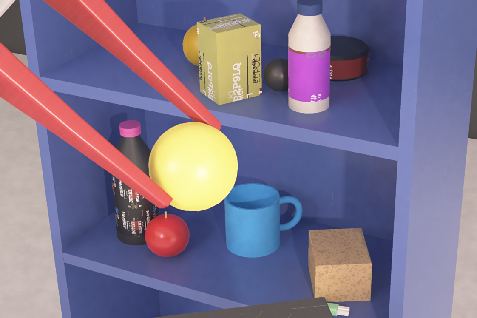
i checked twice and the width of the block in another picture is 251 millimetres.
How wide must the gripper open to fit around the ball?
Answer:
about 39 millimetres
